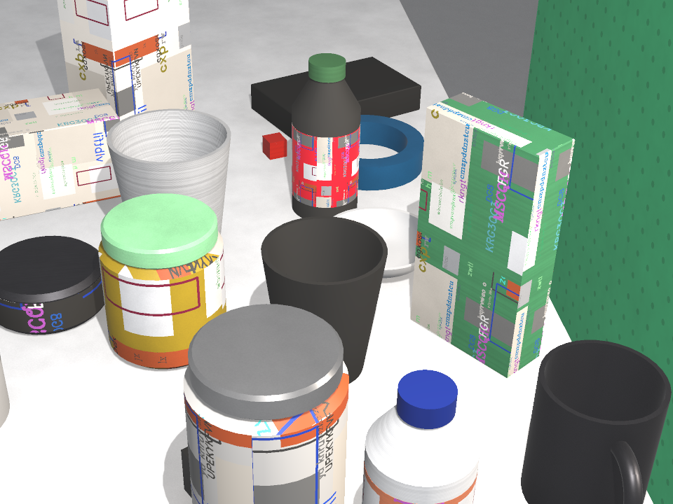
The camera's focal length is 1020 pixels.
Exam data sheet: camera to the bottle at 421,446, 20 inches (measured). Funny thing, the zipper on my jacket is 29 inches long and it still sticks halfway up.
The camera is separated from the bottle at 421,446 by 20 inches.
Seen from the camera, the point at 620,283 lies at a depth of 58 inches.
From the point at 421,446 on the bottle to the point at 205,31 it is 33 inches.
